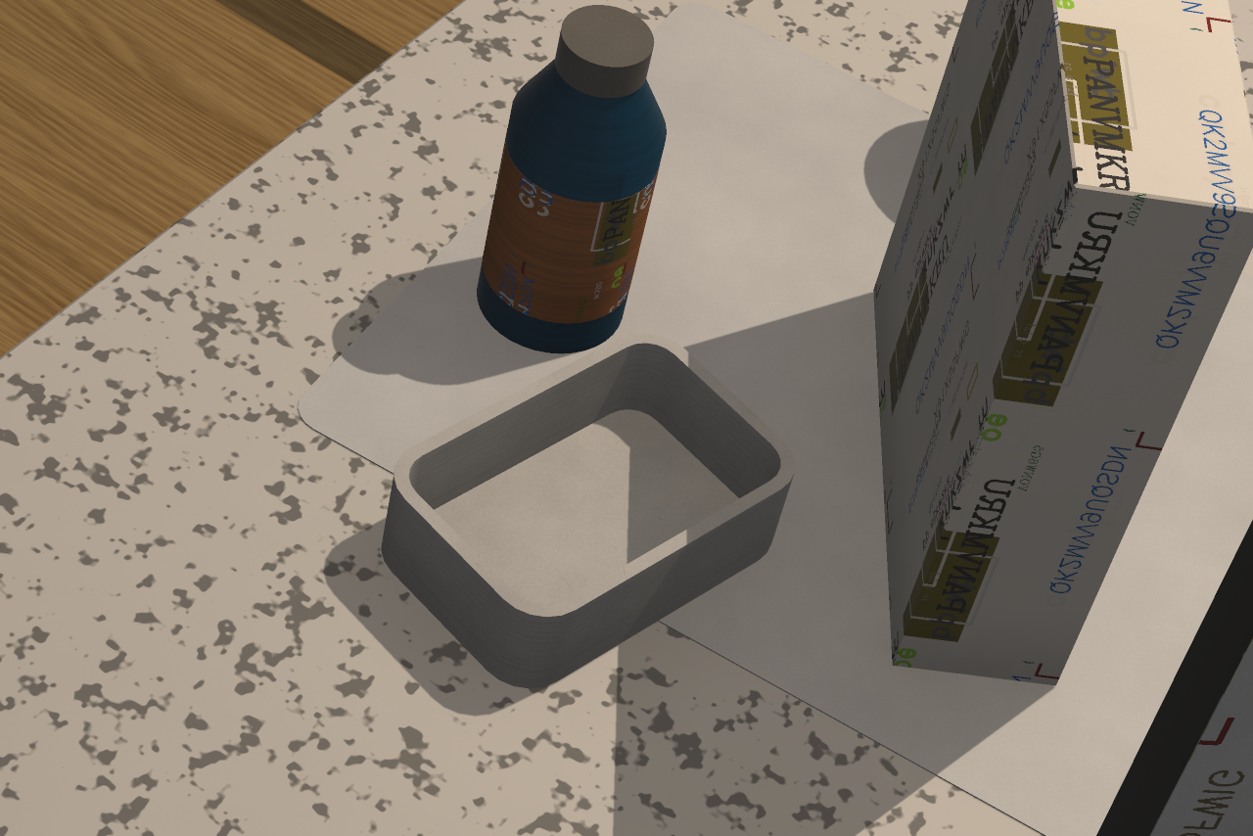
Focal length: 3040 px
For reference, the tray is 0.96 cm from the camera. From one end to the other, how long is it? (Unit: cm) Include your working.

0.96 cm can't be right, so I'll go by the picture.
Depth ~ 96.3 cm
Edges: (421, 602), (746, 406)
Size in pixels = sqrt((746 - 421)**2 + (602 - 406)**2) = 380 px
Physical size = depth * size in pixels / focal length = 96.3 * 380 / 3040 = 12.0 cm
